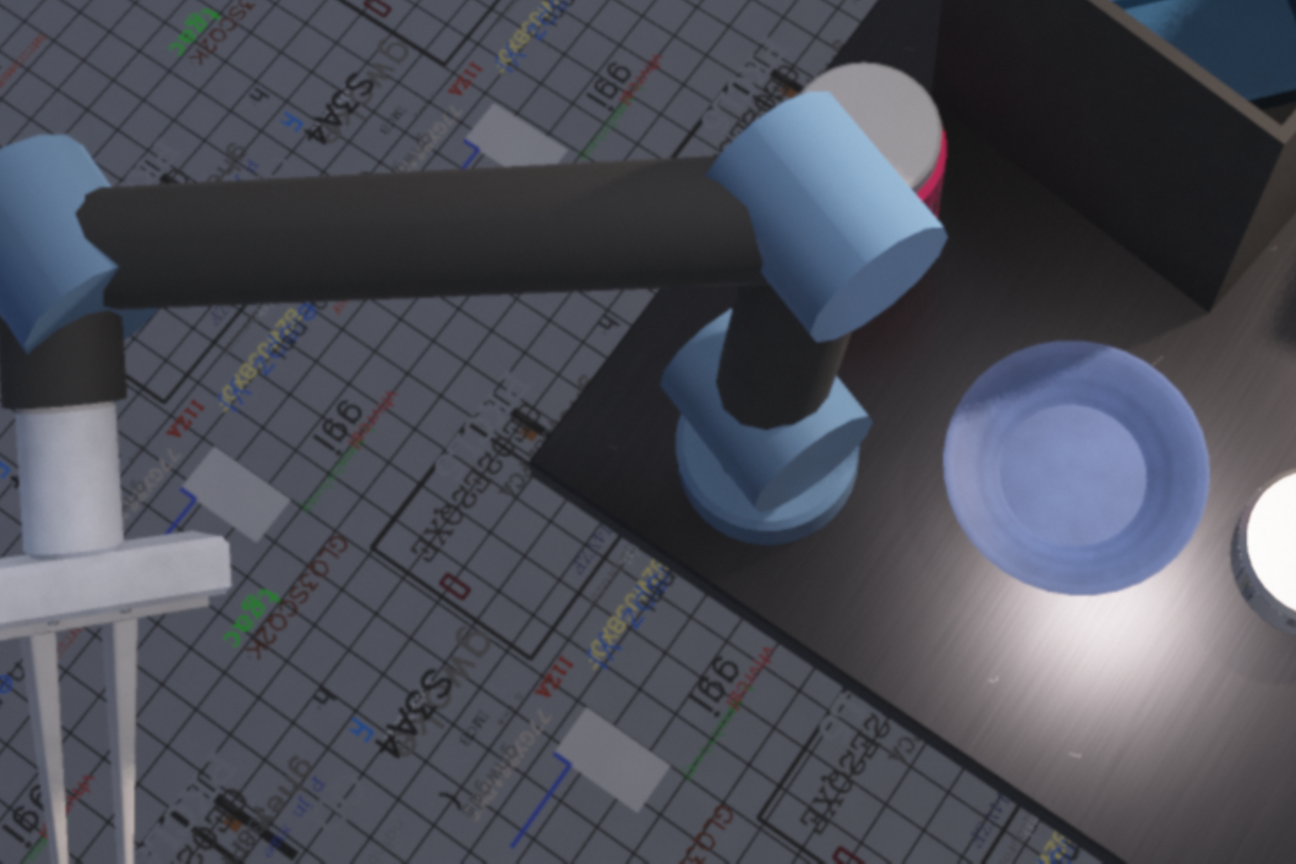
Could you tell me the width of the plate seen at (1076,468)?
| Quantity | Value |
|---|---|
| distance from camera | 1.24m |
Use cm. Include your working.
Distance from the camera ≈ 124.0 cm (given)
Edges: (944, 468), (1208, 468)
Size in pixels = 1208 - 944 = 264 px
Focal length ≈ 2350 px
True size = distance from the camera * size in pixels / focal length = 124.0 * 264 / 2350 = 13.9 cm
